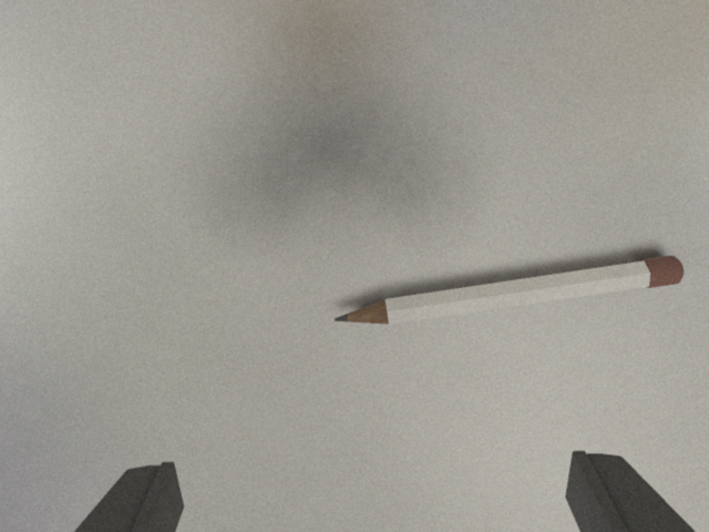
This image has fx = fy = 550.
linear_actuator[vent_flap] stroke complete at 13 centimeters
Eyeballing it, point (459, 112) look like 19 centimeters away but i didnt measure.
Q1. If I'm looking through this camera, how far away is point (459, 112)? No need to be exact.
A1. The depth is 13 centimeters.

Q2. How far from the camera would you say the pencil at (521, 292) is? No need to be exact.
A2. 15 centimeters.

